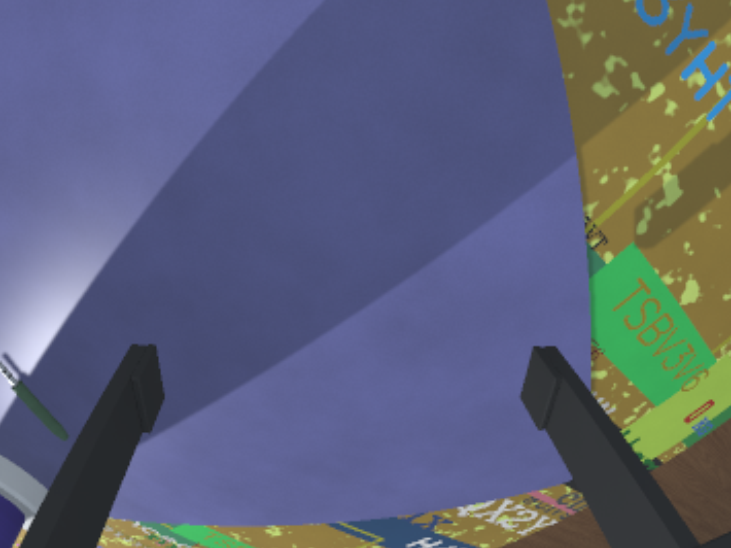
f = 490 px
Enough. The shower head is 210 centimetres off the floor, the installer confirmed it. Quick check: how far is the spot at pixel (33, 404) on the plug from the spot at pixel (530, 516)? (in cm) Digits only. 26.2
